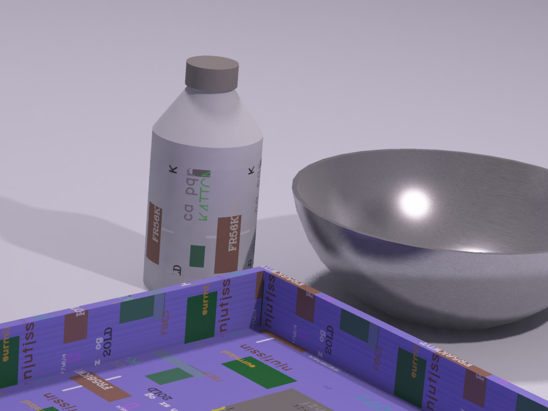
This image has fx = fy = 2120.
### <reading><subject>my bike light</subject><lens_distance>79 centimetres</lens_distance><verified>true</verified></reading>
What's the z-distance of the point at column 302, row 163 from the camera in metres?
1.483 m.

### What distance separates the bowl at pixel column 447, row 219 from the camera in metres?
1.306 m.

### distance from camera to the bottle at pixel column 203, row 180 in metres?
1.191 m.

